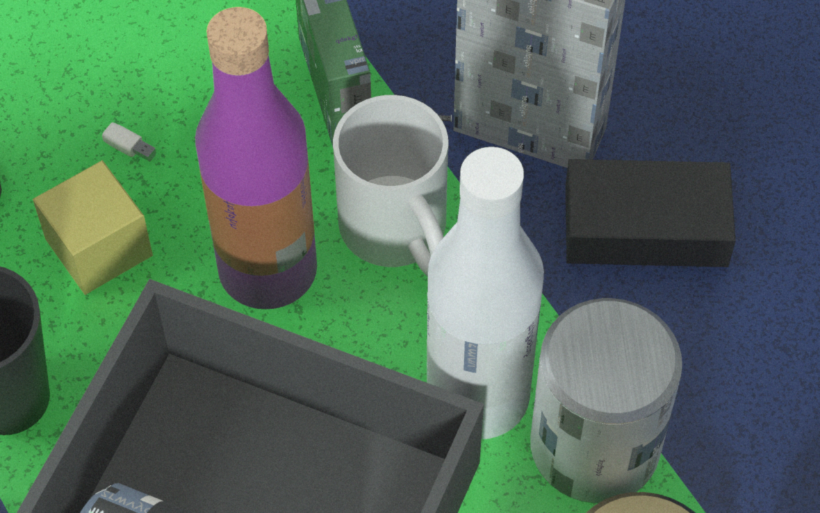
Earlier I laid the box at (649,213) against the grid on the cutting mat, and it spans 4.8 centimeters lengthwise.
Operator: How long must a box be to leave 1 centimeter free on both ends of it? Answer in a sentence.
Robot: That comes to 6.8 centimeters.
